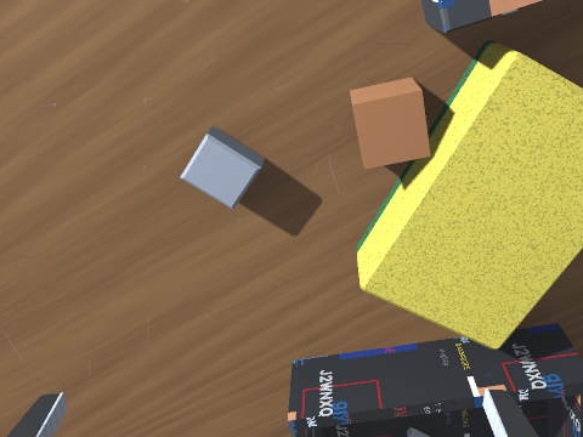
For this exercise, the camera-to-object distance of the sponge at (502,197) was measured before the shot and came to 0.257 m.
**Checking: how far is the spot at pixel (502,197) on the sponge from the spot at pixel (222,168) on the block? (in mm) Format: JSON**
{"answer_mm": 142}

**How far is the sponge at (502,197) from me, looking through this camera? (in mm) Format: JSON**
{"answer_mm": 257}

